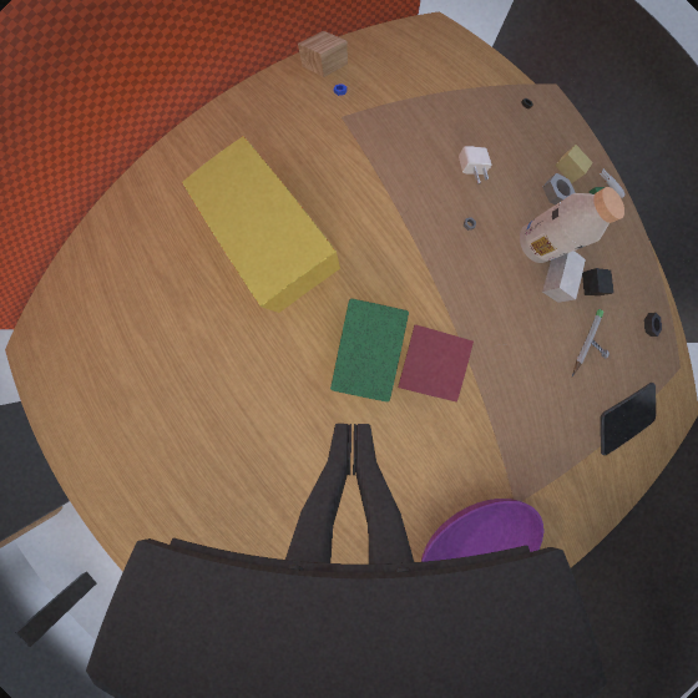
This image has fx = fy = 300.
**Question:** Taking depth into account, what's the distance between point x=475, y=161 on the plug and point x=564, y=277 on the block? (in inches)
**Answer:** 6.5 in

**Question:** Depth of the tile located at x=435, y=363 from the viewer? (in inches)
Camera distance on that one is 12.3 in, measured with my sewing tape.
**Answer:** 12.3 in

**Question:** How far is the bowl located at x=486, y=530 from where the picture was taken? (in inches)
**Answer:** 12.5 in

